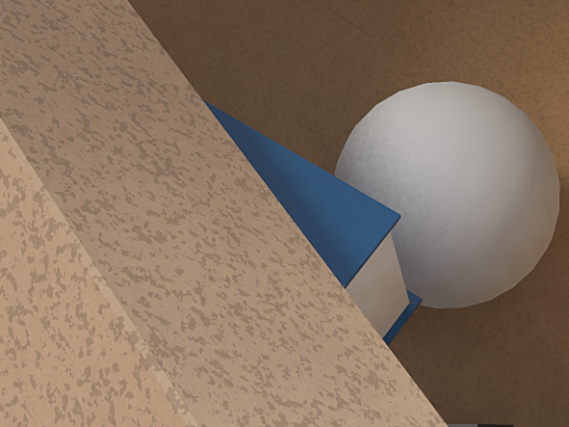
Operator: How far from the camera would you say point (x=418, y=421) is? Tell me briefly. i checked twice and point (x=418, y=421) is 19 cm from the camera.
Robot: No need to estimate: it's 19 cm.
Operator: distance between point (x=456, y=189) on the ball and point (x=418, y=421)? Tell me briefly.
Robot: 11.7 cm
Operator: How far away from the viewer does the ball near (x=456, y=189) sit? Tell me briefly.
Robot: The camera is 29.9 cm from the ball near (x=456, y=189).
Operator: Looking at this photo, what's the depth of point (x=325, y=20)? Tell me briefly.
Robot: That's 37.6 cm.
